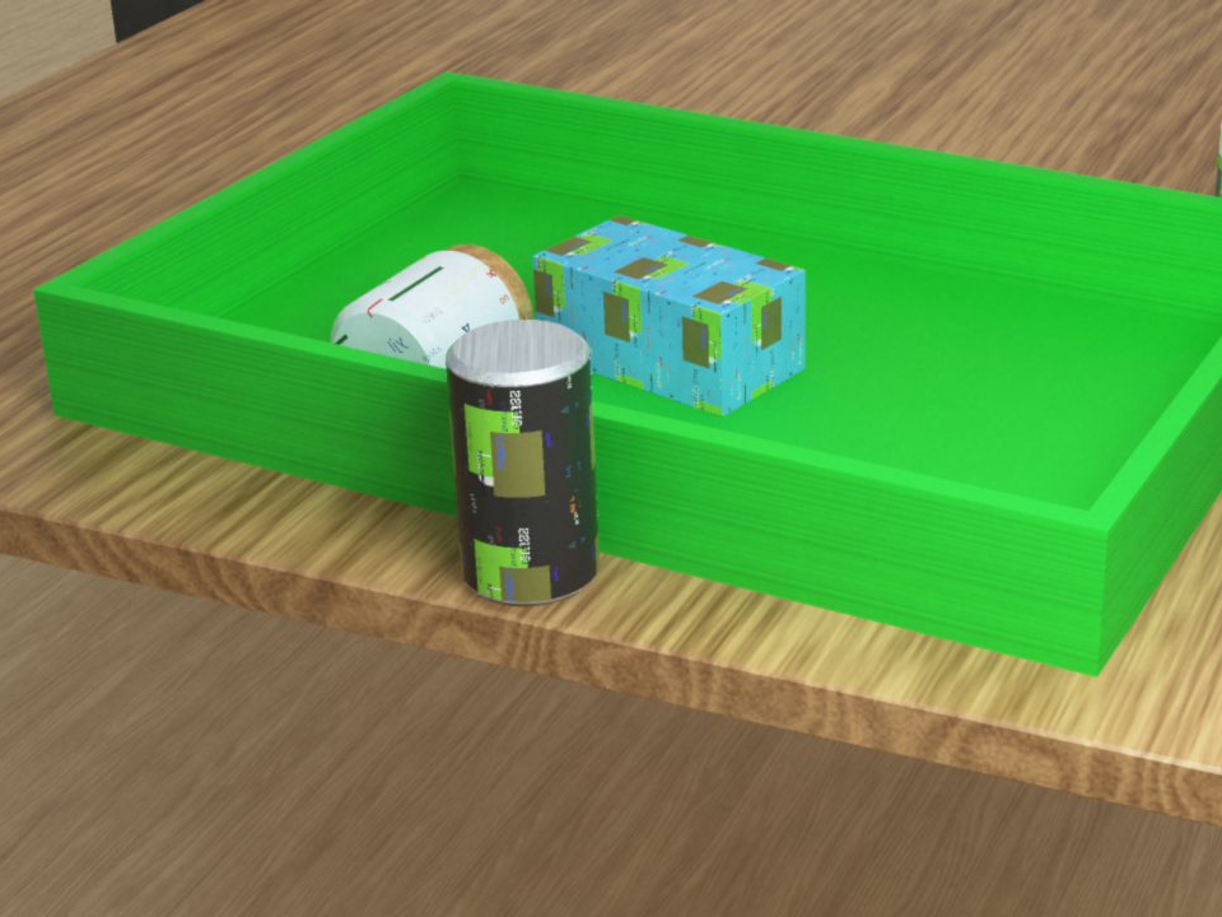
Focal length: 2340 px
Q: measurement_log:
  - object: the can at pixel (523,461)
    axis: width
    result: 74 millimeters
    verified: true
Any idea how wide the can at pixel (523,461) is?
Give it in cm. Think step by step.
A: Real span = 7.4 cm (as stated)
There's nothing to calculate: the width is 7.4 cm.
